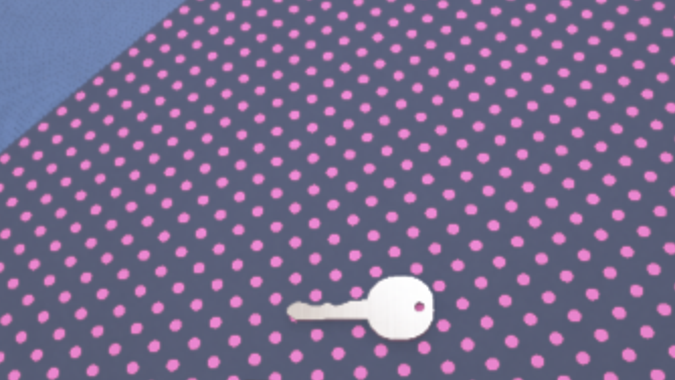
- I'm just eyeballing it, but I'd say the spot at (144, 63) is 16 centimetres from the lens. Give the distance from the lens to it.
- 30.1 centimetres
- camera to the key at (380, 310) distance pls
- 22.7 centimetres
